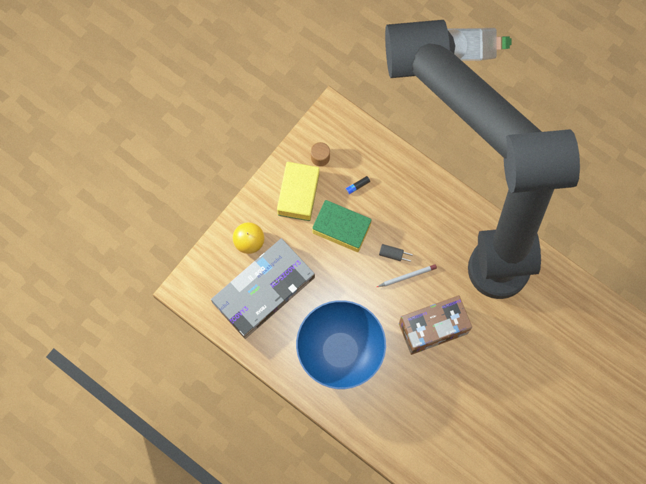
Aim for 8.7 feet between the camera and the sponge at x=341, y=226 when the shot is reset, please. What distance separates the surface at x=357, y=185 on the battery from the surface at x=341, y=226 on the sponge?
0.3 feet
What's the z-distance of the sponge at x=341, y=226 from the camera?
7.2 feet
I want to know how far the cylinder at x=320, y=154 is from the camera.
7.3 feet
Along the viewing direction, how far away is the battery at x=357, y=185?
7.3 feet
